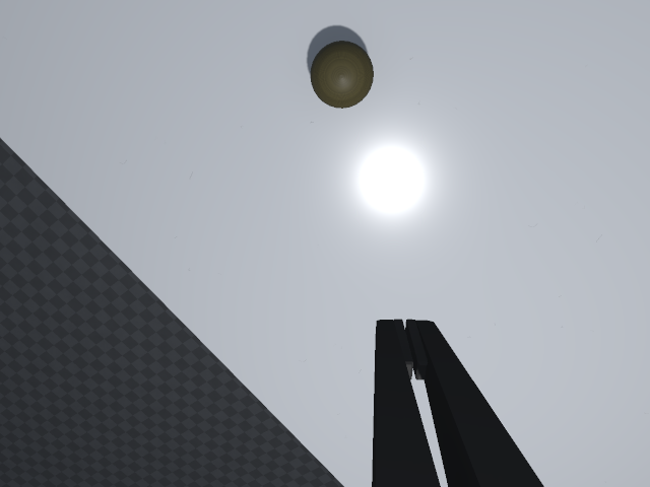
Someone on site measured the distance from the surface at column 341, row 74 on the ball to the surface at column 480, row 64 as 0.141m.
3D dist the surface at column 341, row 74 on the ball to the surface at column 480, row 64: 0.141m
